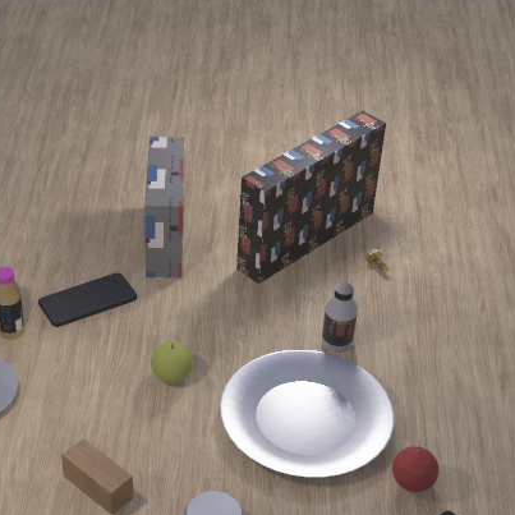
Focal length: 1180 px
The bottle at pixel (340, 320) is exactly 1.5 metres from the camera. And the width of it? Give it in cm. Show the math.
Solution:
Distance from the camera = 150.0 cm, as given
Endpoints: (325, 315), (356, 319)
Size in pixels = √((356 - 325)² + (319 - 315)²) = 31 px
True size = distance from the camera · size in pixels / focal length = 150.0 · 31 / 1180 = 3.9 cm
